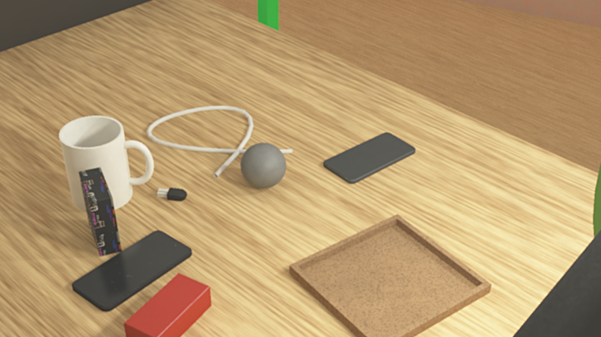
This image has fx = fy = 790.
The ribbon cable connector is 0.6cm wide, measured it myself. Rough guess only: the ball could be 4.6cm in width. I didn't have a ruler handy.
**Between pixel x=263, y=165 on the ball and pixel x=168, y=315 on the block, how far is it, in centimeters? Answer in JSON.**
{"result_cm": 29.8}

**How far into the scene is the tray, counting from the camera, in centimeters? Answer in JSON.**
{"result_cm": 100.2}

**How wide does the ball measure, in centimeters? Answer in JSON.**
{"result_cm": 6.4}

